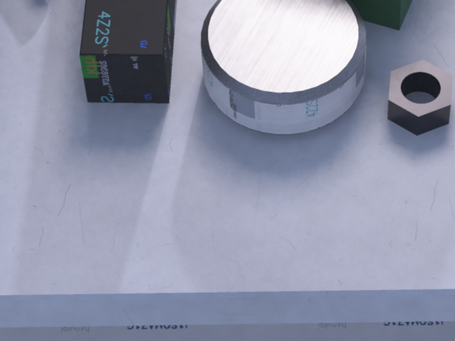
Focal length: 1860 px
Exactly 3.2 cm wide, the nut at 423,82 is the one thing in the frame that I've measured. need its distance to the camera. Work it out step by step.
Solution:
Actual size = 3.2 cm, as given
Edges: (389, 95), (450, 99)
Size in pixels = √((450 − 389)² + (99 − 95)²) = 61 px
Distance = focal length × actual size / size in pixels = 1860 × 3.2 / 61 = 97.6 cm
